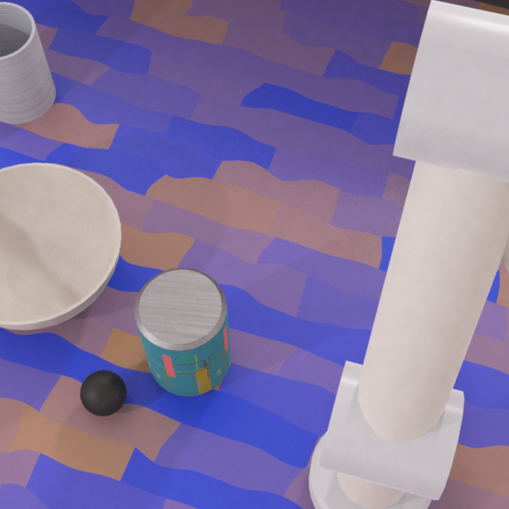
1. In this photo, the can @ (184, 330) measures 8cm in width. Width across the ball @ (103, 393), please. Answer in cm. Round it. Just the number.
4
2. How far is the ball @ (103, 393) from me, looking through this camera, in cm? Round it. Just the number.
84
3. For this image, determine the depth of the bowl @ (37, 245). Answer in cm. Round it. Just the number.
96
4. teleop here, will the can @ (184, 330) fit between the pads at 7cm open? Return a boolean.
False
